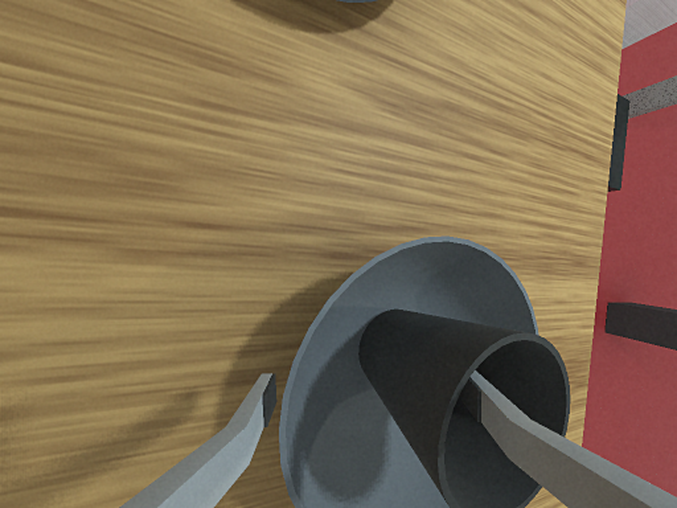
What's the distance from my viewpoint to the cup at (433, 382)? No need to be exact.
about 10 centimetres
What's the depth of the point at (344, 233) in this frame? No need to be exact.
about 18 centimetres
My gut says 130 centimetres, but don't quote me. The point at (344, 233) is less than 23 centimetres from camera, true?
yes
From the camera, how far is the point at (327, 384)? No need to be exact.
about 17 centimetres
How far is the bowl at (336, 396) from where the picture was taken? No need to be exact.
about 17 centimetres
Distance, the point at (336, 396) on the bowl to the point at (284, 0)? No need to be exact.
about 25 centimetres
